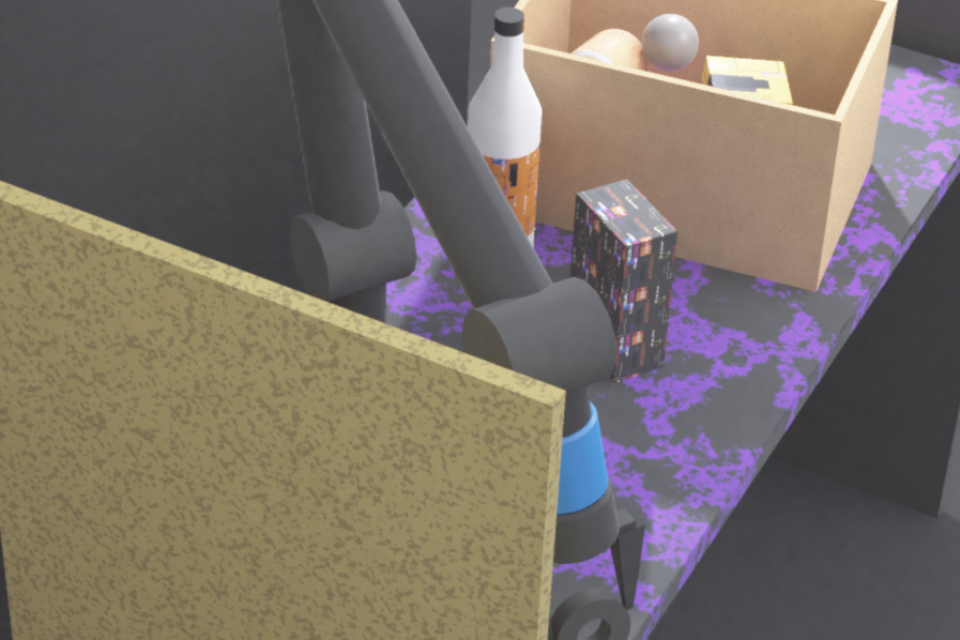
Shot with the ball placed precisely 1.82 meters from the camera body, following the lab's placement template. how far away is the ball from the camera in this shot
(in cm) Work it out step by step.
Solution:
Depth = 182.0 cm (your figure)
No estimate is needed, so the answer is 182.0 cm.
